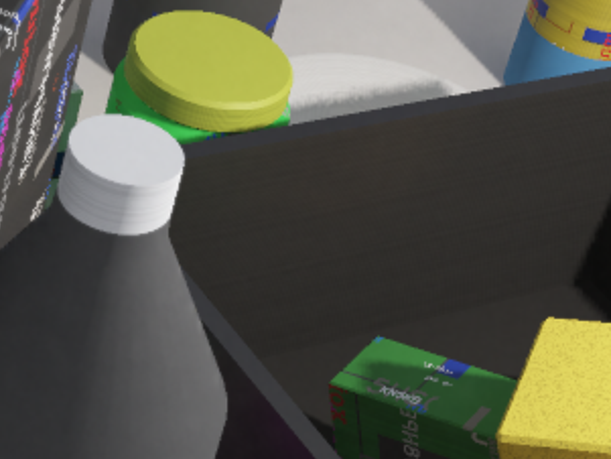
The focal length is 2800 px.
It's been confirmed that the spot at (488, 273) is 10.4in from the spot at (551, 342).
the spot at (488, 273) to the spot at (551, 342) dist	10.4in
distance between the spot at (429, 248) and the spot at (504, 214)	2.1in
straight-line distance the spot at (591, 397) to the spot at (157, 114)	12.5in
